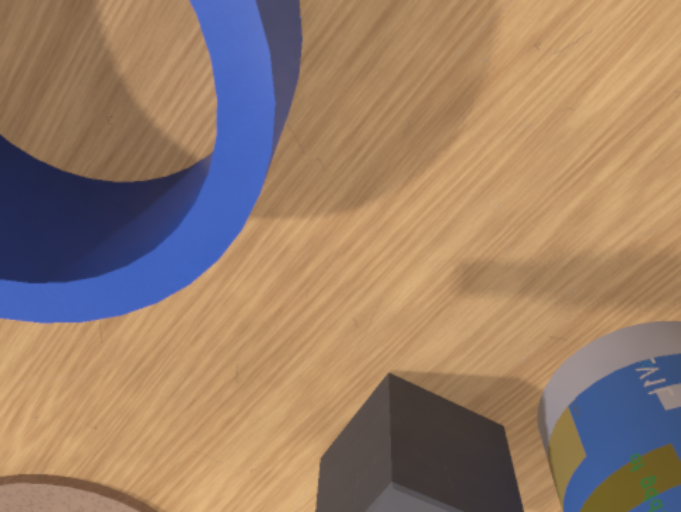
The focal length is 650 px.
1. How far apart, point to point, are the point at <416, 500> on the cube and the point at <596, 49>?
Around 11.6 cm
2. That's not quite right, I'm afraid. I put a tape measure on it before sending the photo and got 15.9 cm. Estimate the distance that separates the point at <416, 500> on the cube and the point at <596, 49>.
15.9 cm
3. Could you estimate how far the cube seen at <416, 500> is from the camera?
Around 22 cm
